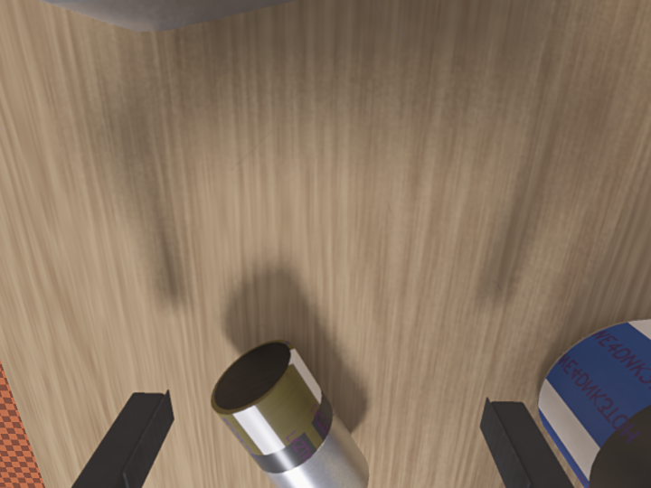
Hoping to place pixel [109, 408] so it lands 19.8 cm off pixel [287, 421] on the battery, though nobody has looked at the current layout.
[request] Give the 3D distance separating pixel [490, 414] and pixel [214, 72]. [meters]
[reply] 0.132
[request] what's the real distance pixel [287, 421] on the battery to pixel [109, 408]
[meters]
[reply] 0.087
